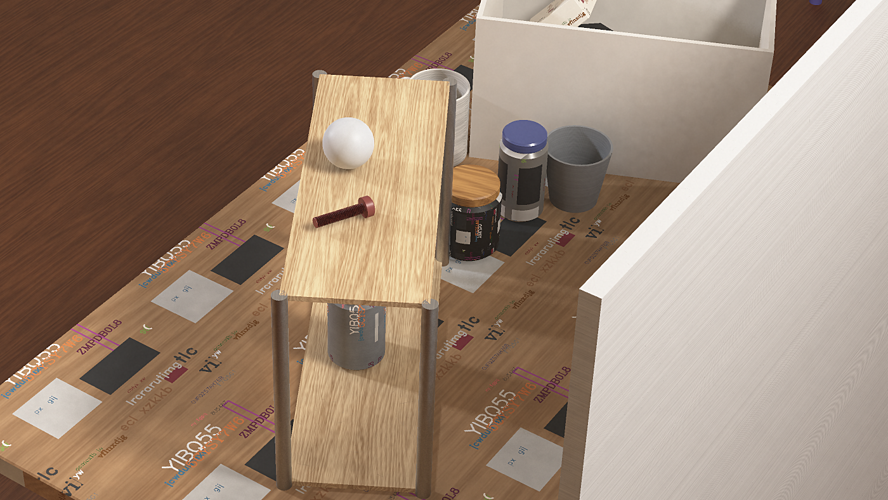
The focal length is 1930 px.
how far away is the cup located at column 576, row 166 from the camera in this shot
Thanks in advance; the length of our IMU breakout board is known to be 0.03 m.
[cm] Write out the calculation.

True size ≈ 11.4 cm
Edge pixels: (578, 212), (580, 126)
Apparent size = sqrt((580 - 578)^2 + (212 - 126)^2) = 86 px
Distance = focal length * true size / apparent size = 1930 * 11.4 / 86 = 255.8 cm
